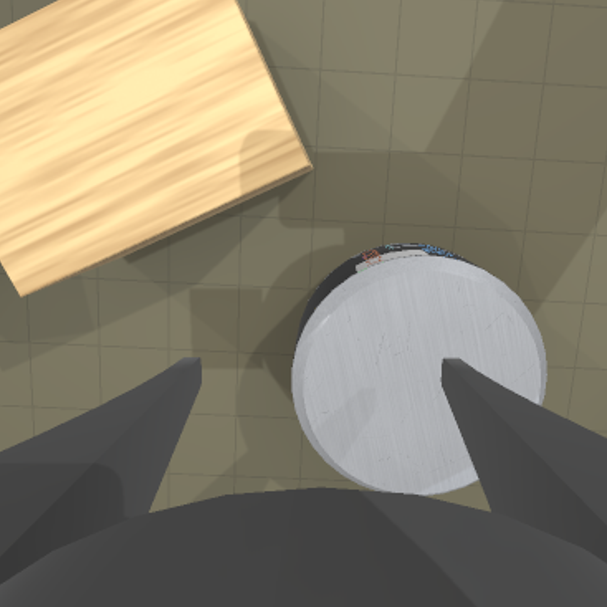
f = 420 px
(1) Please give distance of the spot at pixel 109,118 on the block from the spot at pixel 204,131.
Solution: 0.023 m
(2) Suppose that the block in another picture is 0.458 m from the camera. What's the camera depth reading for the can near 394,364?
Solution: 0.138 m
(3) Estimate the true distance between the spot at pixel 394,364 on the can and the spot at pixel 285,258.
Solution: 0.058 m
